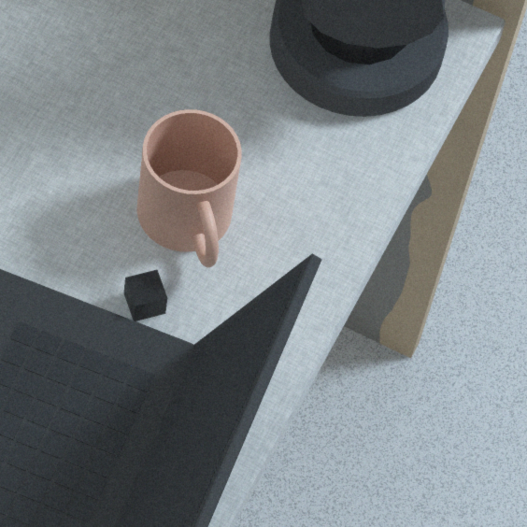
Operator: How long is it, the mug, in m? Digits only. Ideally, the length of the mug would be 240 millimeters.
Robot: 0.11
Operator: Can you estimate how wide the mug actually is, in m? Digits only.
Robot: 0.07
